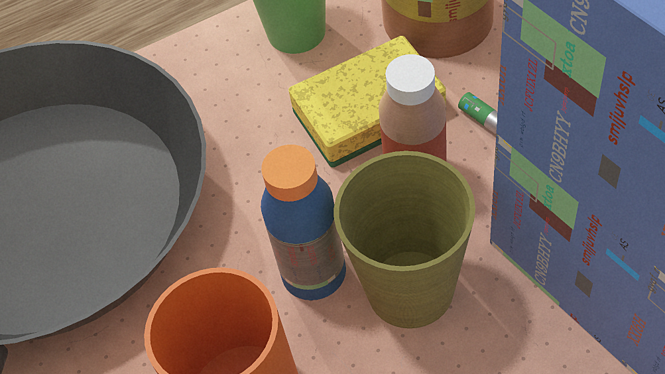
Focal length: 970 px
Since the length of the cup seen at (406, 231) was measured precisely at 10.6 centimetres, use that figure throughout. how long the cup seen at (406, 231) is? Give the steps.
True size = 10.6 cm, as given
Answer: 10.6 cm
